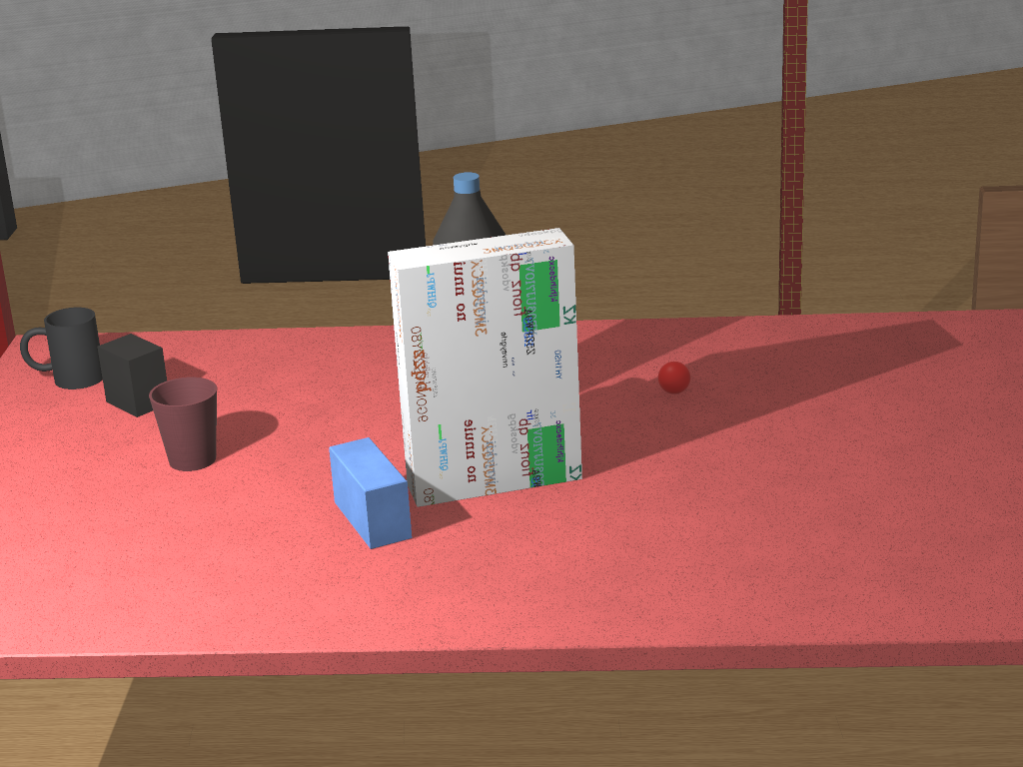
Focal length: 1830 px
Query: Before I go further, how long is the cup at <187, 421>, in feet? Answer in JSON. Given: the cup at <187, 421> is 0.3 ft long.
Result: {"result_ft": 0.3}
